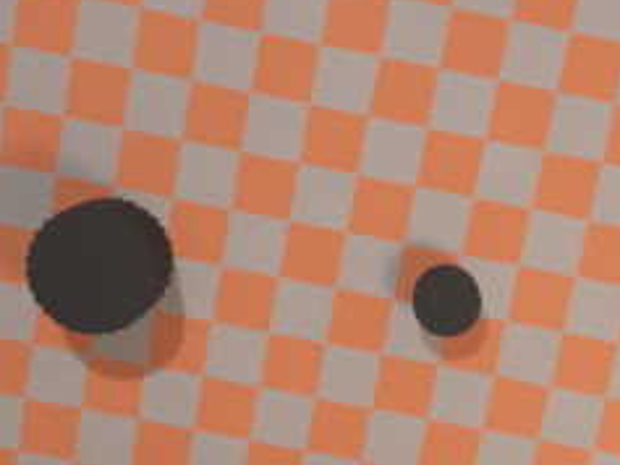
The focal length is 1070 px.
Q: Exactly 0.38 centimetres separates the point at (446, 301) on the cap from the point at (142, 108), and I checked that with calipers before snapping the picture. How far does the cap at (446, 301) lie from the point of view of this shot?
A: 39.7 centimetres
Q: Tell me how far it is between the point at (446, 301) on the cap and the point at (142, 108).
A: About 13.5 centimetres, going by the photo. Is 0.38 centimetres a typo?
